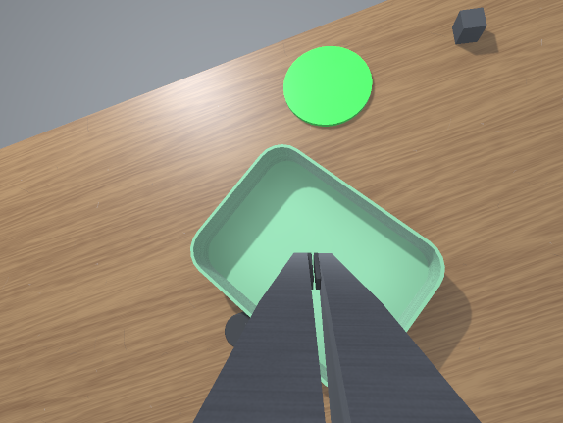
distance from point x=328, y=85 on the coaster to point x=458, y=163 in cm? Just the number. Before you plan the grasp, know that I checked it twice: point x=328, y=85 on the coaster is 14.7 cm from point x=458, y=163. 14.7
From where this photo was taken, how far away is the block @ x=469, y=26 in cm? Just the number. 29
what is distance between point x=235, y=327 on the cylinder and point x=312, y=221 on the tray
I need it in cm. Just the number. 11.4
